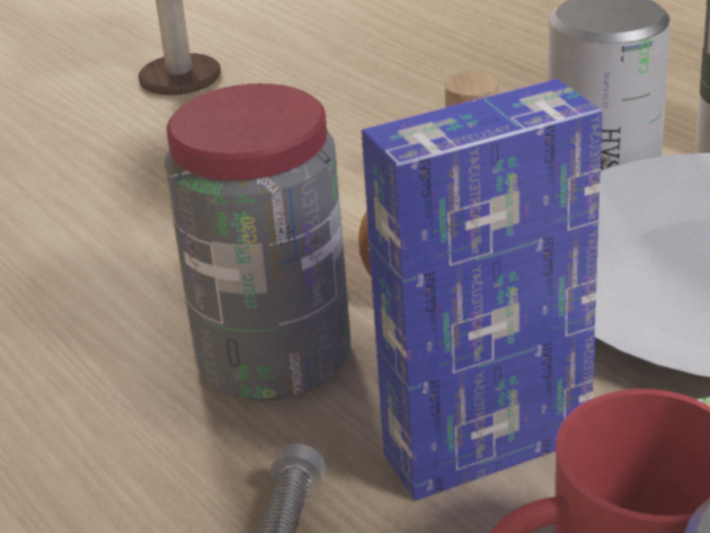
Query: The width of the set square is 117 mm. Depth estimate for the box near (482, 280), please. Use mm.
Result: 541 mm.
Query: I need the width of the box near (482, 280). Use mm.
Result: 101 mm.
